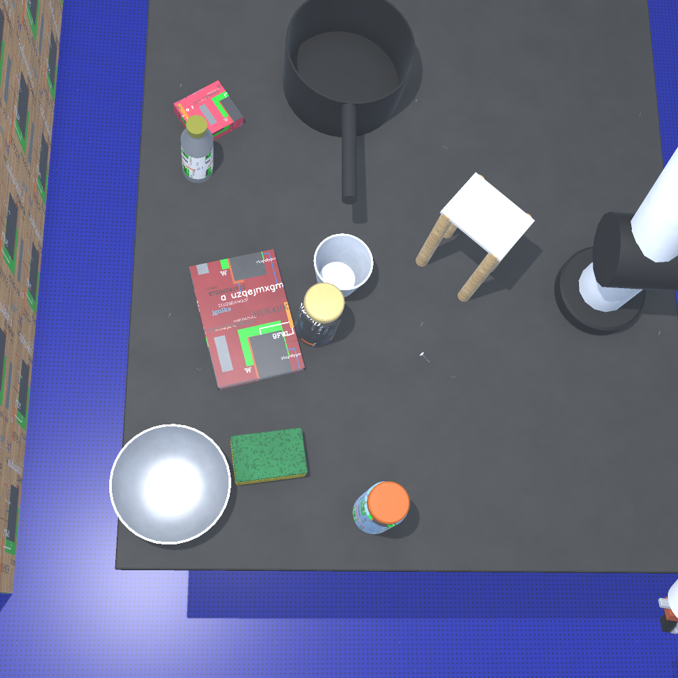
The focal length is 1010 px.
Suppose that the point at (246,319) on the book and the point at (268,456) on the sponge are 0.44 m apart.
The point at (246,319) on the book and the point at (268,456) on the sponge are 0.44 m apart.
